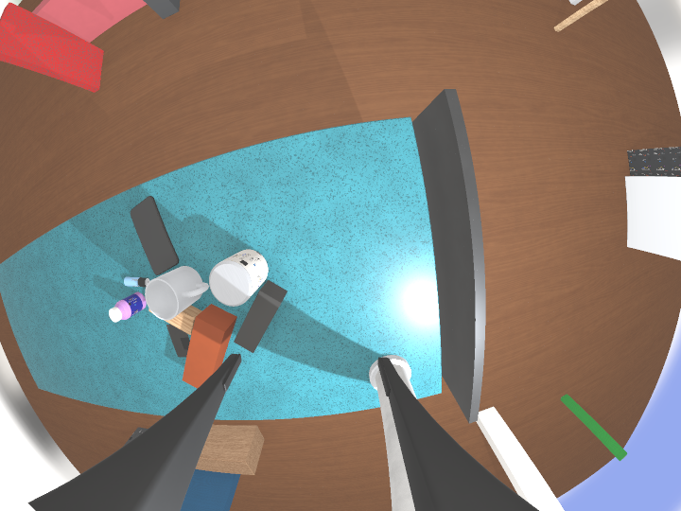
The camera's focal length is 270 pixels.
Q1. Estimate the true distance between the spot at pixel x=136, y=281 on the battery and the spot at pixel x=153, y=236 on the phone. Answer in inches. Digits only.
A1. 4.5

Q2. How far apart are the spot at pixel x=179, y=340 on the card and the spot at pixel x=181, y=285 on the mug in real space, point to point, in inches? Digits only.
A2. 7.6

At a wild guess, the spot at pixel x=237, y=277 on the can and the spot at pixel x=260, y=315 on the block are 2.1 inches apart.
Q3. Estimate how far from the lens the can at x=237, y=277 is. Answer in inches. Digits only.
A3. 15.3

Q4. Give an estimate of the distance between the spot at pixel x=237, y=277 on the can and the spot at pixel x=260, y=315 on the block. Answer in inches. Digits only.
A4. 3.7

